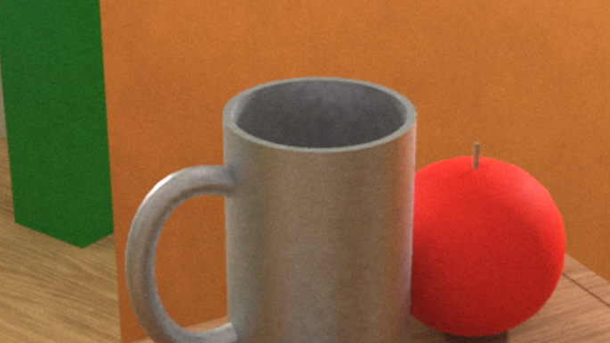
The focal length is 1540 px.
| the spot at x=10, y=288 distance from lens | 2856 millimeters |
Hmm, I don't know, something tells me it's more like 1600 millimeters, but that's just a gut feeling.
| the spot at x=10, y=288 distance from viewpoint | 2856 millimeters |
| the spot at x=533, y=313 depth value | 578 millimeters |
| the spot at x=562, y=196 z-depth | 1280 millimeters |
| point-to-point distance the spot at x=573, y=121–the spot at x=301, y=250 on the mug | 778 millimeters |
